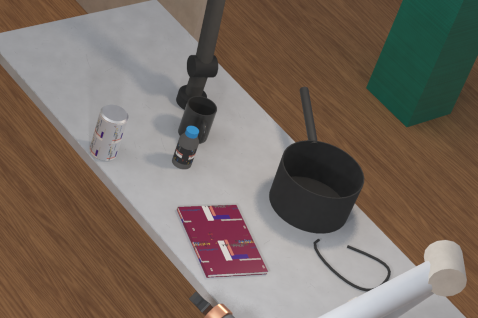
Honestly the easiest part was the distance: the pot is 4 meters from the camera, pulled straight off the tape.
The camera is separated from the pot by 4 meters.
